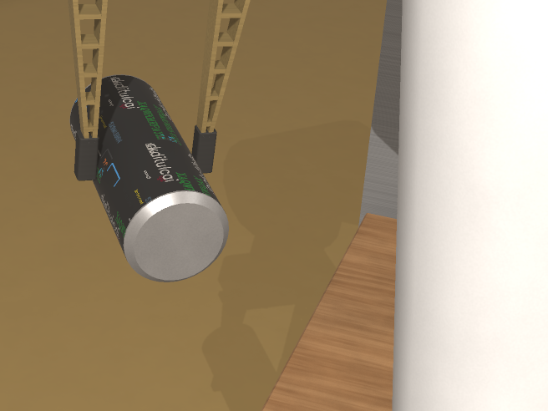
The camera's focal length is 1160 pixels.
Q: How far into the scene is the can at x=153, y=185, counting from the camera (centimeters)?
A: 56cm
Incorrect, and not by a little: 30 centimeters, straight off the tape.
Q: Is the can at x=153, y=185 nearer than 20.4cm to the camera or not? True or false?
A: false
